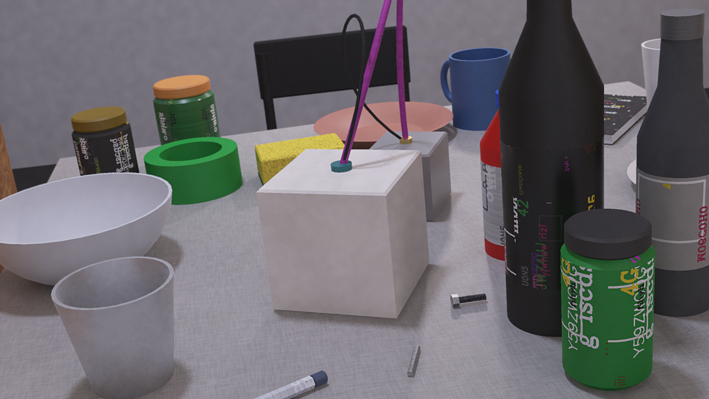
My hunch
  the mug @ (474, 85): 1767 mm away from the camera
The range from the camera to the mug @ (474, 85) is 1190 mm.
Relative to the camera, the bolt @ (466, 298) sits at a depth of 745 mm.
